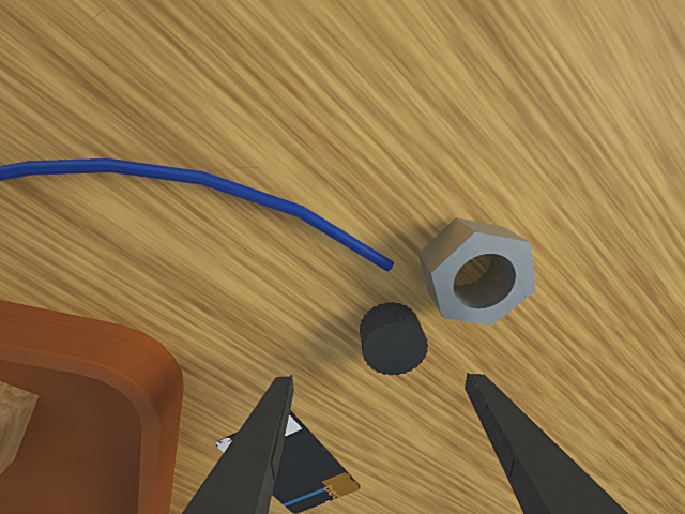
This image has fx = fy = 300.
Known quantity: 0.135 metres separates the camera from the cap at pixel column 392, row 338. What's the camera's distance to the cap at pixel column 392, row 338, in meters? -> 0.135
